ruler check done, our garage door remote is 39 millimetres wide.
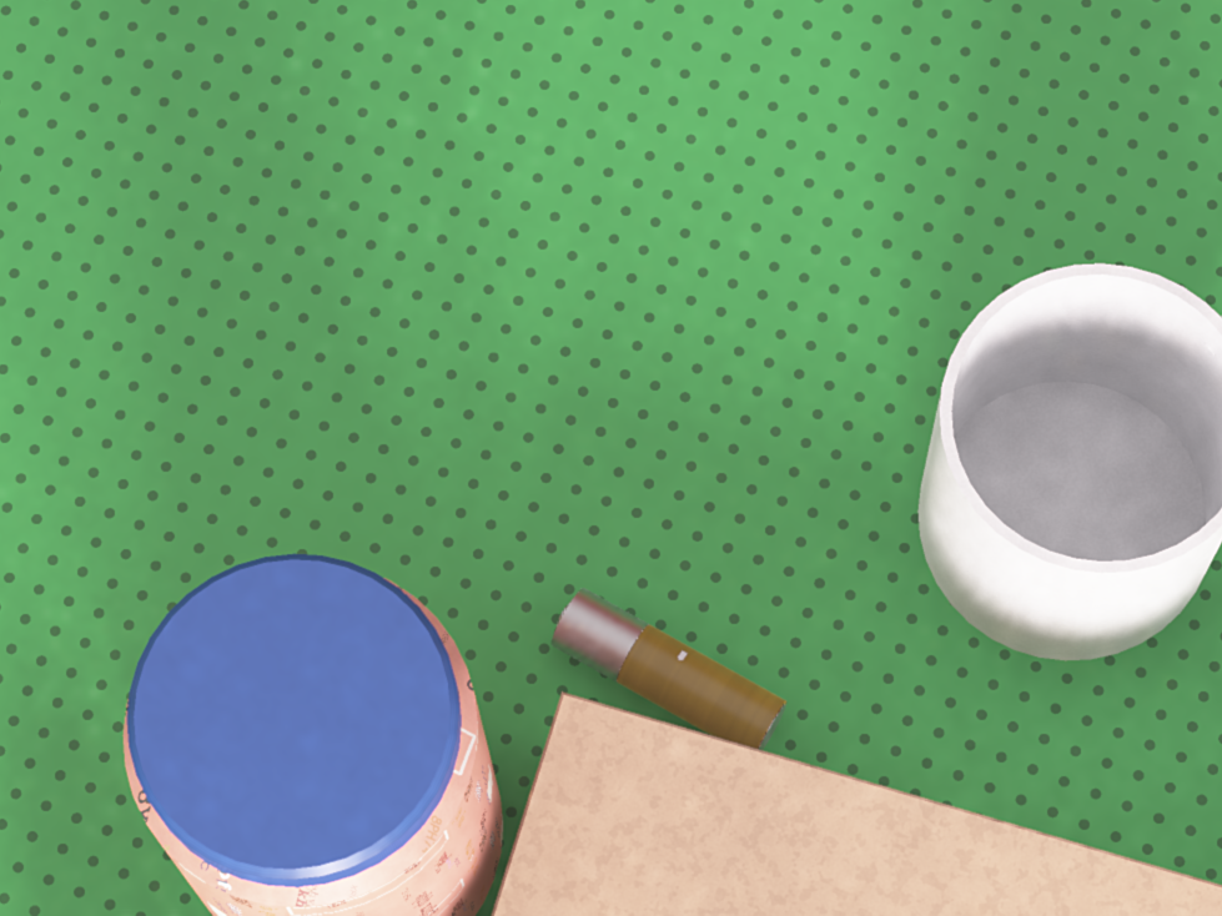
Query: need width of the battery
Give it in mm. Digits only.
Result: 18
